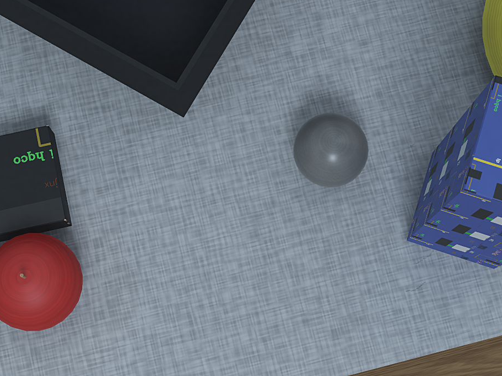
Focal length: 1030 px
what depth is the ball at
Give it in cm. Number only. 74.7
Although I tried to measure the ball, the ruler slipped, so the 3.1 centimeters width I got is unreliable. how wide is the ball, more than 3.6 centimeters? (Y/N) Y
